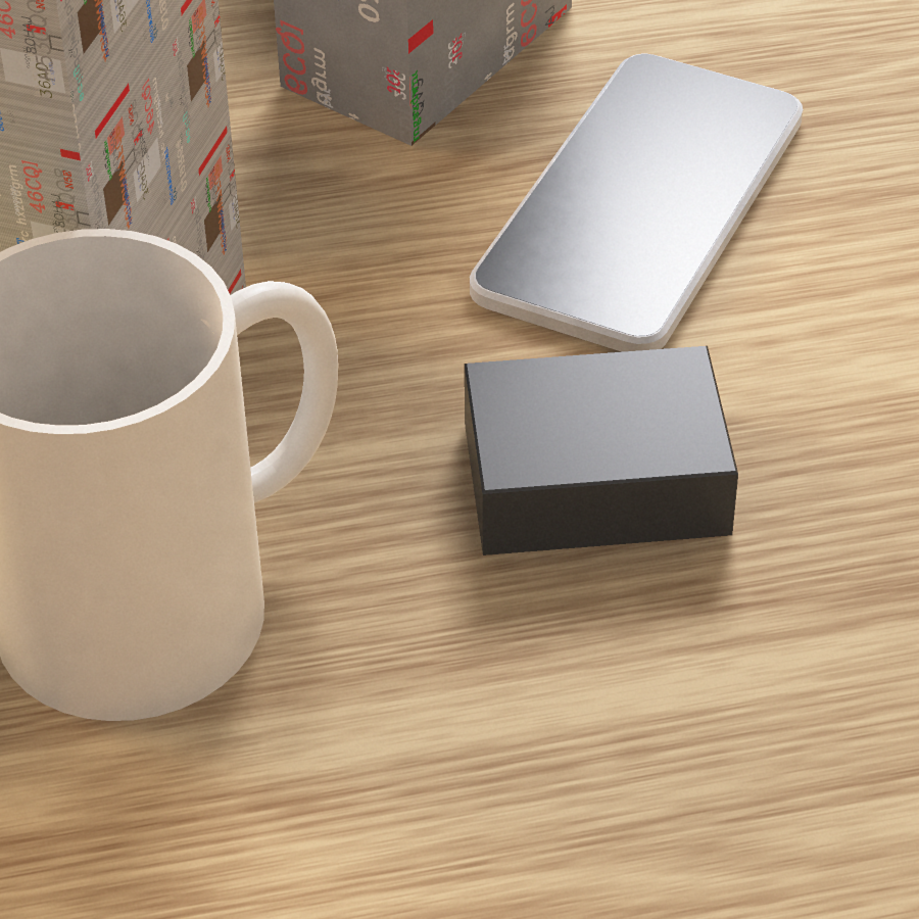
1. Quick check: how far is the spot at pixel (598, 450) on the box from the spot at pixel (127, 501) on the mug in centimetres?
approx. 15.7 cm
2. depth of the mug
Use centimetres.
approx. 63.7 cm
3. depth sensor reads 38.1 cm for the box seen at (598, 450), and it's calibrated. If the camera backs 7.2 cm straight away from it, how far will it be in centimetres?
45.3 cm
